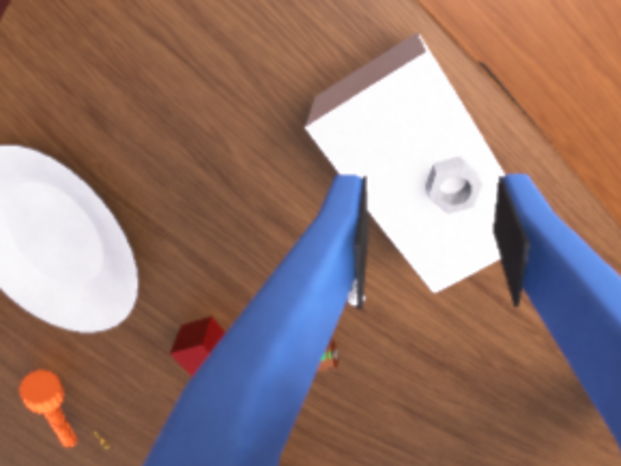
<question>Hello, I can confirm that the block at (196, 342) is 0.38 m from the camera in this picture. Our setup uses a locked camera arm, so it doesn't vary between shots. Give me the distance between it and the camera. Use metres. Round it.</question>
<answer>0.38 m</answer>
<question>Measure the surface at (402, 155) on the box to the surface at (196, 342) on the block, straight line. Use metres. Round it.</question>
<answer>0.23 m</answer>
